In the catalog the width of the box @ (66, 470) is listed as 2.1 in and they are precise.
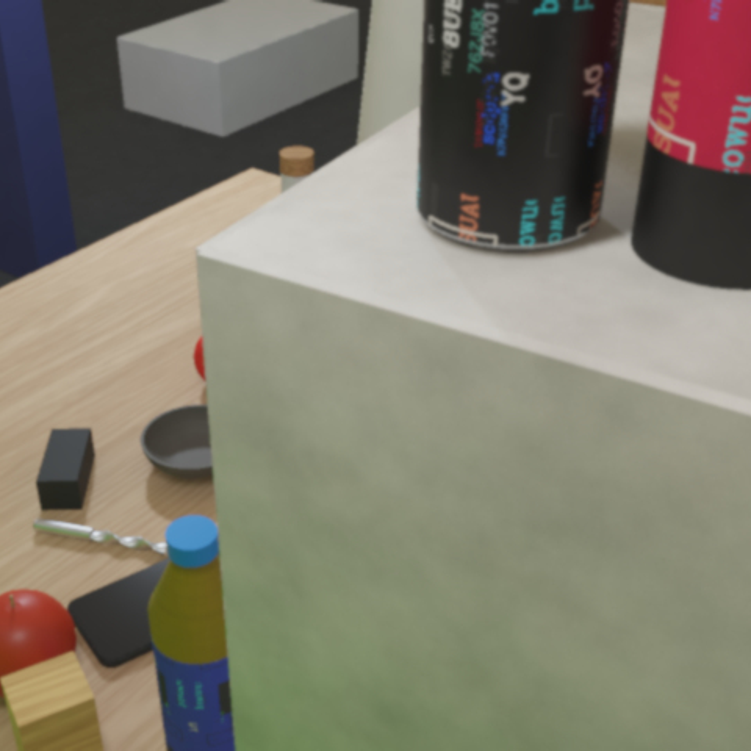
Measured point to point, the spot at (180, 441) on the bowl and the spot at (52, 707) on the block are 18.9 in apart.
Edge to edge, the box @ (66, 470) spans 2.1 in.
